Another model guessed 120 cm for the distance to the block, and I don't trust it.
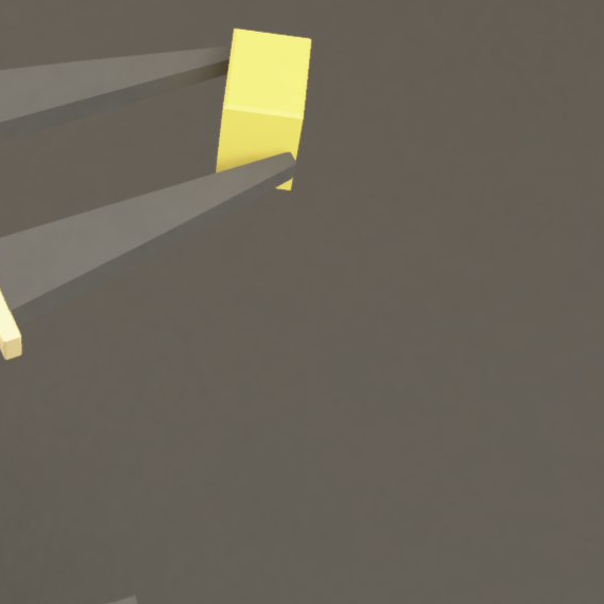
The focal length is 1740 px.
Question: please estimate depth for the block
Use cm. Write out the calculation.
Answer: True span ≈ 2.8 cm
Edge pixels: (225, 100), (302, 110)
Span in pixels = √((302 - 225)² + (110 - 100)²) = 78 px
Distance = focal length × true span / span in pixels = 1740 × 2.8 / 78 = 62.5 cm
